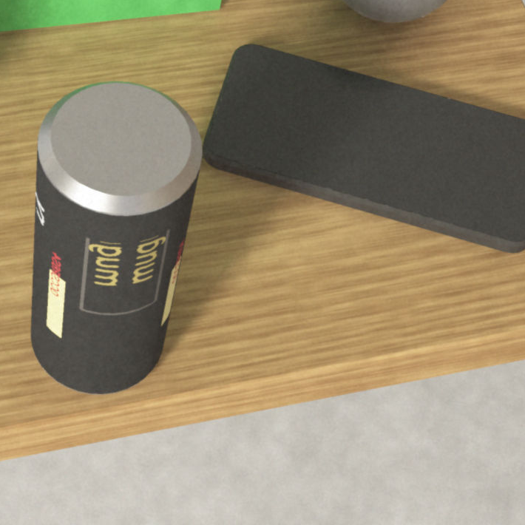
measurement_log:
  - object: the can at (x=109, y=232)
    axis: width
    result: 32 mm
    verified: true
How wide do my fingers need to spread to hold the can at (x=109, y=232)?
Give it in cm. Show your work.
Actual size = 3.2 cm (your figure)
No estimate is needed, so the answer is 3.2 cm.
